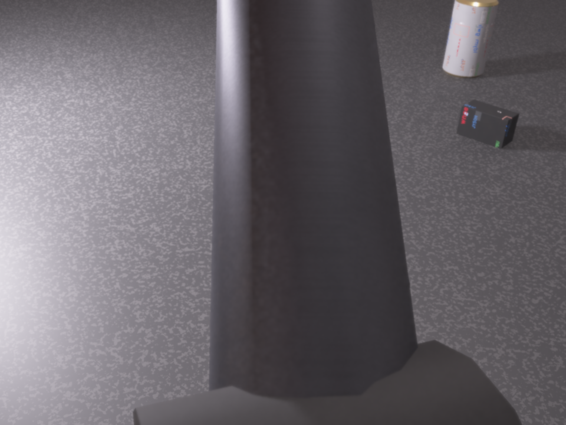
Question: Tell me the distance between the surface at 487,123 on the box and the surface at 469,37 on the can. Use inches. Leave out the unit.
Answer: 9.5

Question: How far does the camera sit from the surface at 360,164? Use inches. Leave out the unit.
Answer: 7.2

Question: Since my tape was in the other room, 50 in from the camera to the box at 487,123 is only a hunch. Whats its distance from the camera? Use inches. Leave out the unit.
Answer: 34.6

